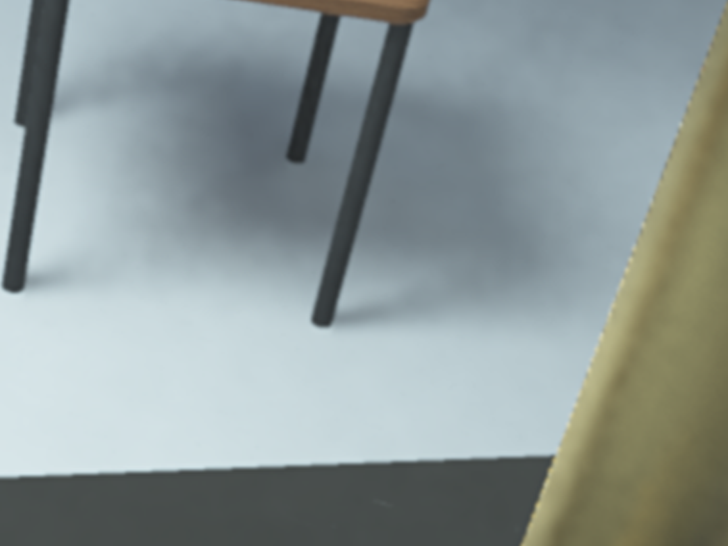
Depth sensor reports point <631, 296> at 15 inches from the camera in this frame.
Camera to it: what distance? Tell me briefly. From what you told me, 15 inches.
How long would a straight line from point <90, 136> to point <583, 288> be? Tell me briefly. Straight line: 29.4 inches.
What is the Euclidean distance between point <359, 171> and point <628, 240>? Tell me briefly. Straight line: 25.5 inches.
